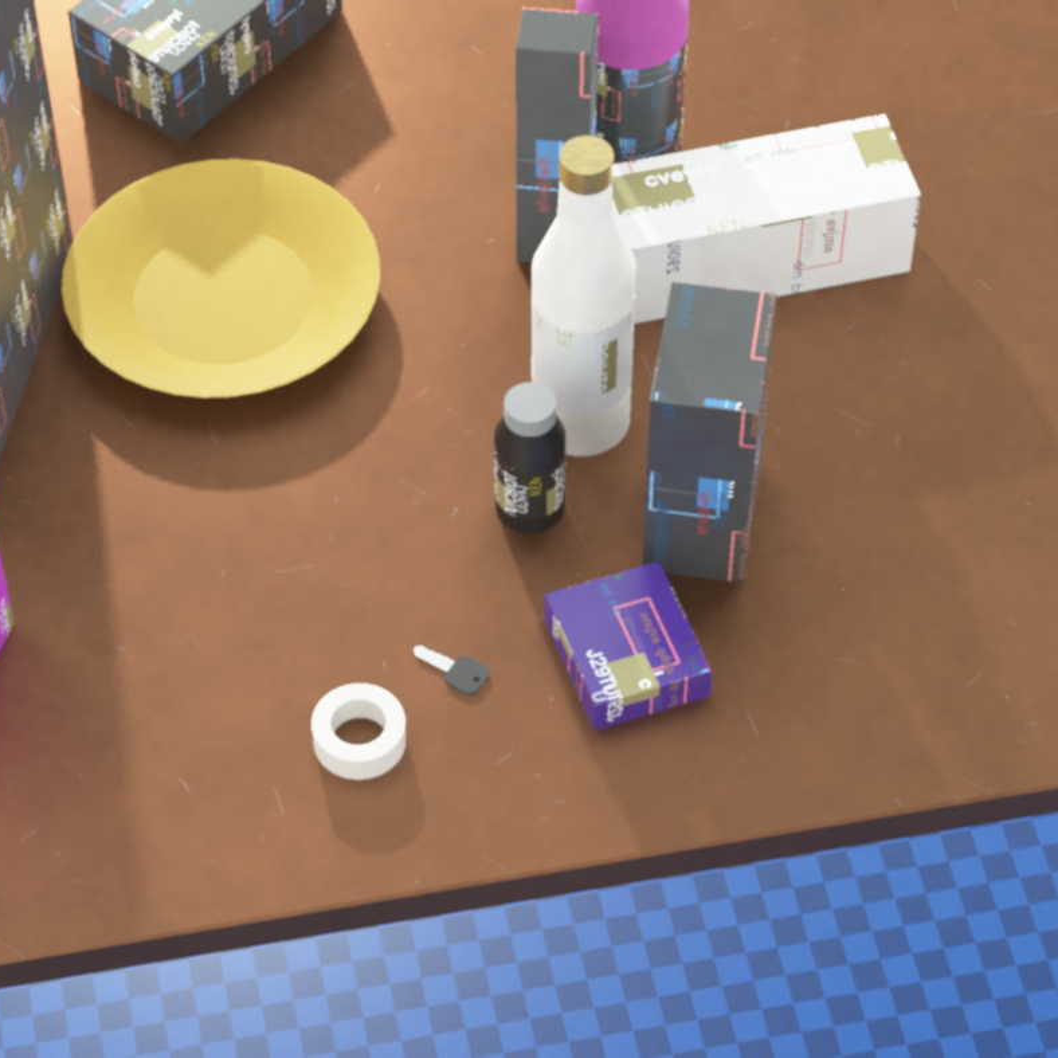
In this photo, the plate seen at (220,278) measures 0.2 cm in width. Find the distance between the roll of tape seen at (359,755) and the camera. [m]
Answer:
1.83 m
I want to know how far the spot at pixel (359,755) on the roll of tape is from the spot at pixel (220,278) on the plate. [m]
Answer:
0.39 m
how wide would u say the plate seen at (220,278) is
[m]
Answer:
That 0.2 cm doesn't fit this picture. I'd estimate 0.2 m.
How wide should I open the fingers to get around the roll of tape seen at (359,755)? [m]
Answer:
0.05 m
